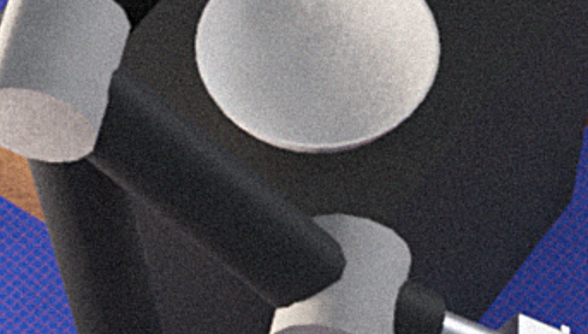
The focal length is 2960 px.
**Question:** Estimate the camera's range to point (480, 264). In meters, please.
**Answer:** 2.61 m.

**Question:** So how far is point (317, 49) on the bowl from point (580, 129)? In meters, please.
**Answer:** 0.38 m.

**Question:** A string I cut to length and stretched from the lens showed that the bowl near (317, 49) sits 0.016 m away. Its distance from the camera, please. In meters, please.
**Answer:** I think there's been a mix-up: it looks like 2.38 m, not 0.016 m.

